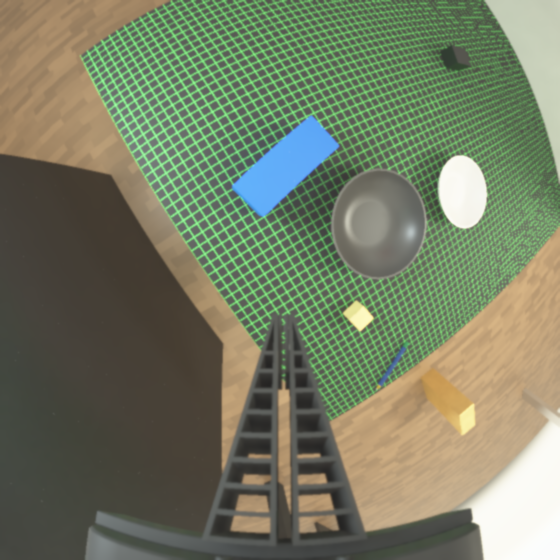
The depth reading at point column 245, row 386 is 1224 mm.
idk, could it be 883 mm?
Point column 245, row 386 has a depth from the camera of 1224 mm.
